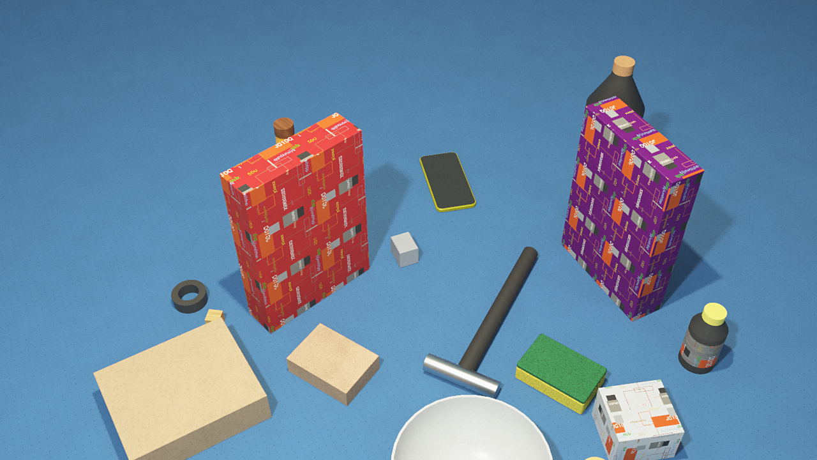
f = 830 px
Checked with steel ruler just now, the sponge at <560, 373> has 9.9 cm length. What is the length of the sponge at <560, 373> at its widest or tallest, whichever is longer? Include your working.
True span = 9.9 cm (given)
There's nothing to calculate: the length is 9.9 cm.
